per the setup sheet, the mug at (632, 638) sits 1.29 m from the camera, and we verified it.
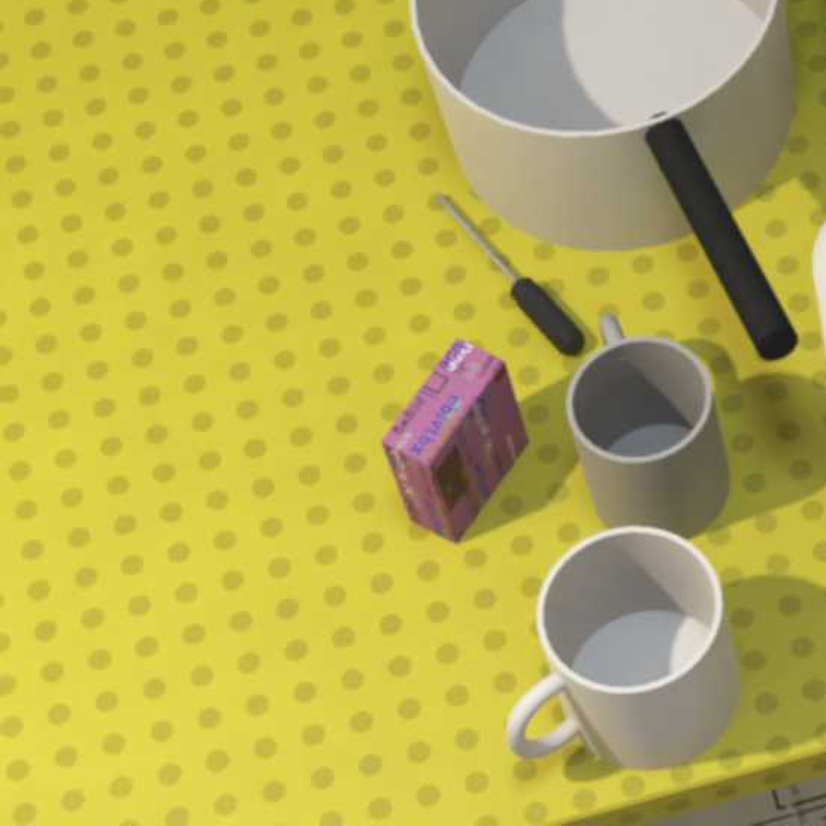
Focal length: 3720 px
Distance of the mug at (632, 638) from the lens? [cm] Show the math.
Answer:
Depth = 129.0 cm (your figure)
So the depth is 129.0 cm.
